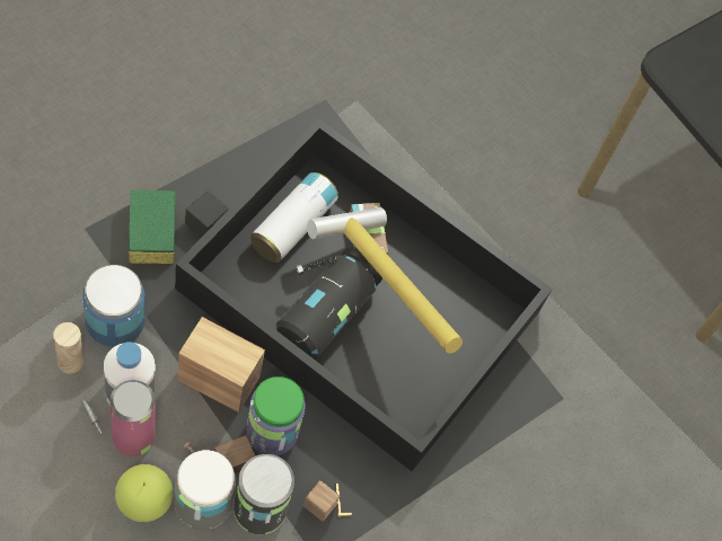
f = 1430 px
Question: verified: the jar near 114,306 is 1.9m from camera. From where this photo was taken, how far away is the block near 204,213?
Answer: 2.05m

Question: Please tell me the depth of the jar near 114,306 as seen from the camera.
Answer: 1.9m

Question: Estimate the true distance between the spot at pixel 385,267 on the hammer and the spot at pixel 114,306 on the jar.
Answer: 0.37m

